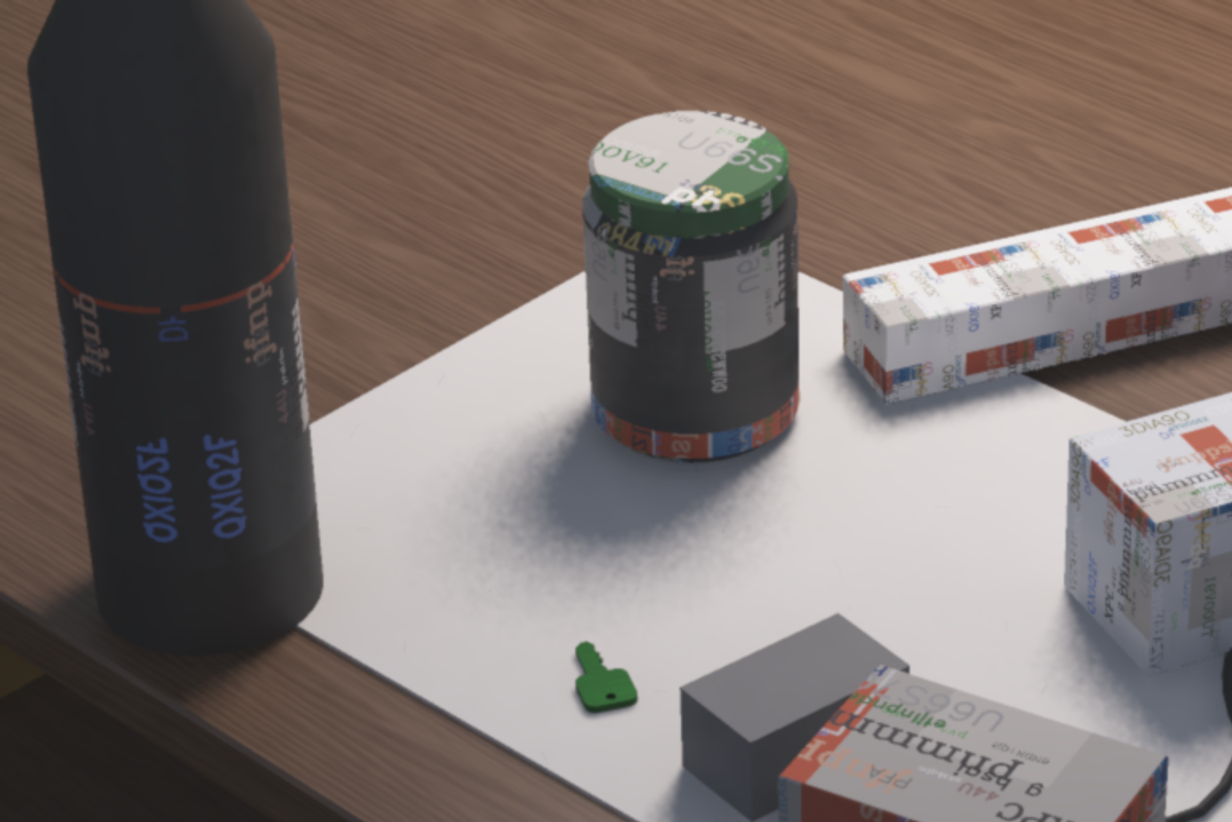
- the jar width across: 8 centimetres
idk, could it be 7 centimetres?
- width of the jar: 8 centimetres
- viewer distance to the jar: 162 centimetres
